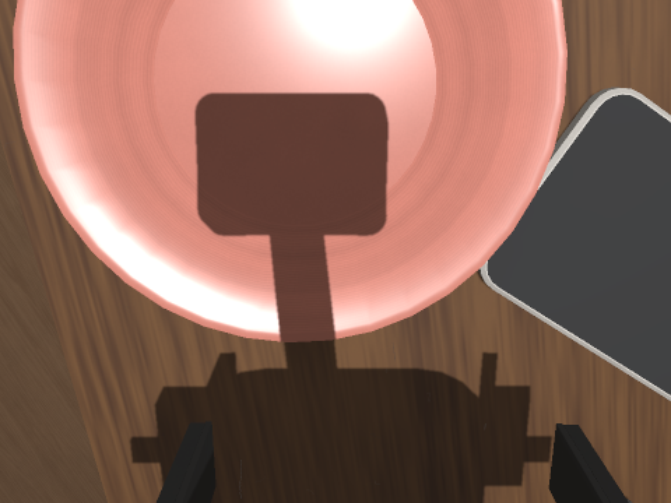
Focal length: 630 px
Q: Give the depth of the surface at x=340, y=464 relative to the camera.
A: about 24.4 cm
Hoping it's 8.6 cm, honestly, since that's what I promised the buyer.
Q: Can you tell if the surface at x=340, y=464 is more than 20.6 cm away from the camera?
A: yes
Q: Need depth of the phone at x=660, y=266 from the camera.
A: about 21.3 cm
